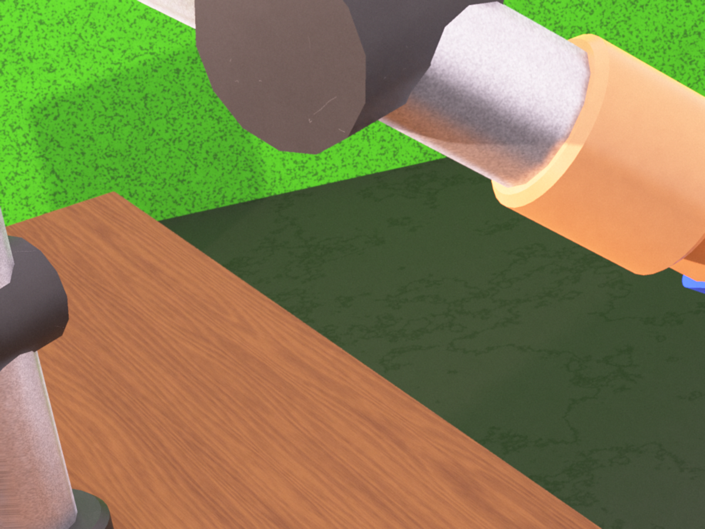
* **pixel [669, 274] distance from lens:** 3218 mm.
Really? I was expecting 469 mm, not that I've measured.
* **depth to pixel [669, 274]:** 3218 mm.
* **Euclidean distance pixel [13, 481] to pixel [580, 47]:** 541 mm.
